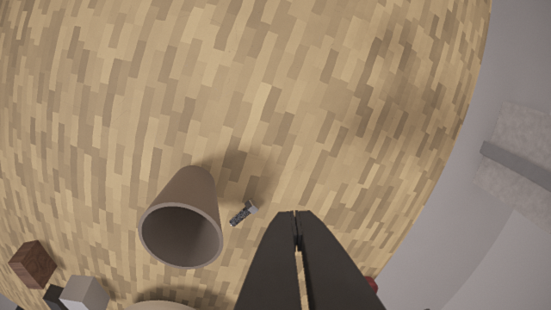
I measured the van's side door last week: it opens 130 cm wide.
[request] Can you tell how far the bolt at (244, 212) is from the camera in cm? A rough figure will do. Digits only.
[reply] 25
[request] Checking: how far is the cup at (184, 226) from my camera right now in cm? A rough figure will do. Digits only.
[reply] 21
